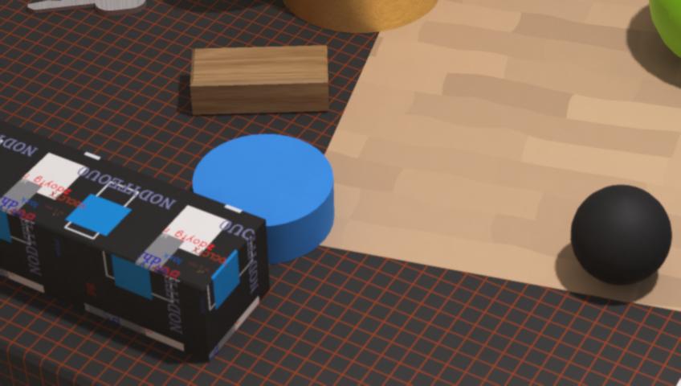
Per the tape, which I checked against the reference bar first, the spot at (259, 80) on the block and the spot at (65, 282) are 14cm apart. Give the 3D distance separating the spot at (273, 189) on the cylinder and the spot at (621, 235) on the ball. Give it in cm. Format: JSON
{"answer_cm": 14}
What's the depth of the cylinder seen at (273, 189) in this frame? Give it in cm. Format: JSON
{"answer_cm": 71}
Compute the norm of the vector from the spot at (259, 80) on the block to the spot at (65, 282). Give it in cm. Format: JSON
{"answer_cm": 14}
